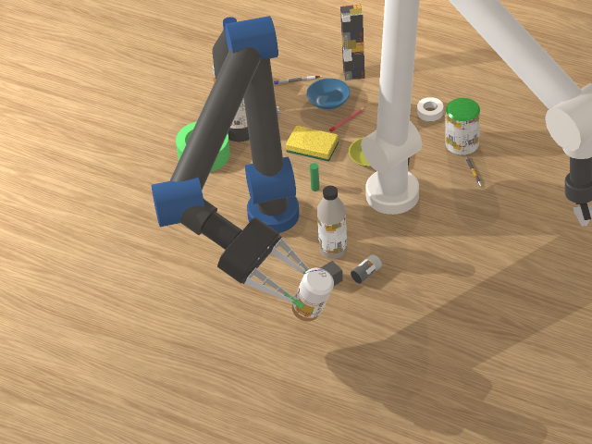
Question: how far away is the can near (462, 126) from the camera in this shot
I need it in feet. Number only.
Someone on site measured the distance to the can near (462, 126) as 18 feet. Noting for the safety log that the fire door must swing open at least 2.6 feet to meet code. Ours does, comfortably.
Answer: 18

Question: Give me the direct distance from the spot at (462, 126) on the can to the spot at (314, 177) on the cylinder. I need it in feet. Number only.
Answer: 1.5

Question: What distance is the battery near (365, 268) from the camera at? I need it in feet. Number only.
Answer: 17.1

